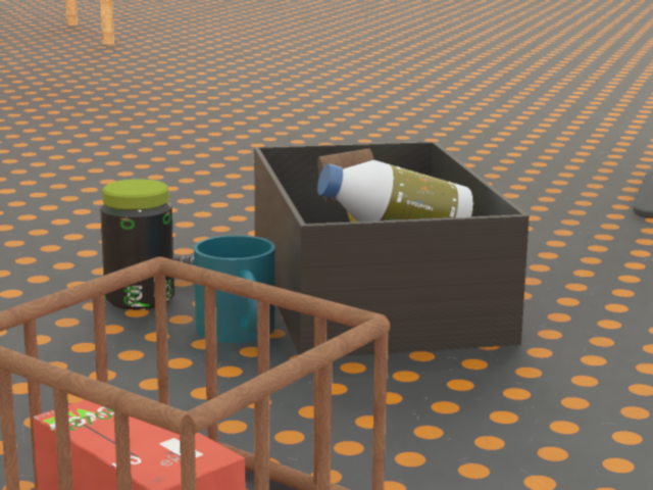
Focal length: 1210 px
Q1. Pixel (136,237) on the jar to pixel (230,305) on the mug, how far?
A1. ~125 mm

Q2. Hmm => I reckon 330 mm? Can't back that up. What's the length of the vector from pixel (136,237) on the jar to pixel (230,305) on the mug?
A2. ~125 mm

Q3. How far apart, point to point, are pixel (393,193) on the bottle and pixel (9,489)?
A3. ~506 mm

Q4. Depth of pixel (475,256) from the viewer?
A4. ~1045 mm

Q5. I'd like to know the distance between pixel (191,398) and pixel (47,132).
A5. ~1051 mm

